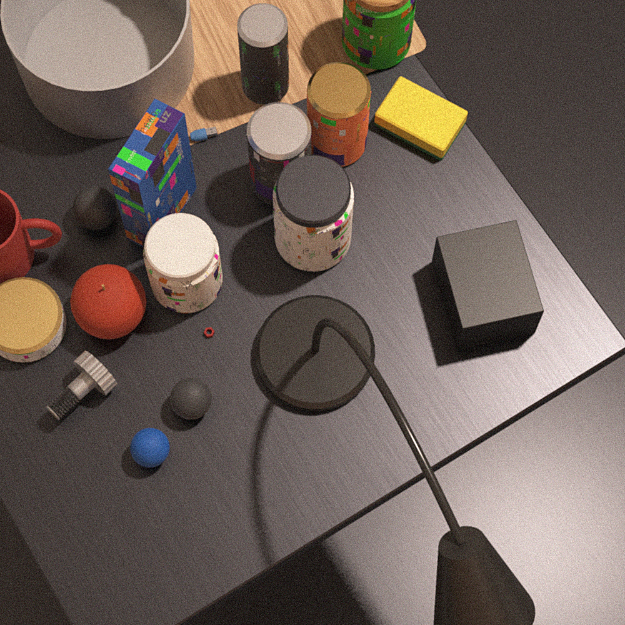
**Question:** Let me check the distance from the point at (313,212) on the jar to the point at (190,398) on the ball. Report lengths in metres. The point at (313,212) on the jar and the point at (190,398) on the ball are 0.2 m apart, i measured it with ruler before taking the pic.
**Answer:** 0.2 m

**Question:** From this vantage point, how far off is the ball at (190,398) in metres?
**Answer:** ~1.4 m

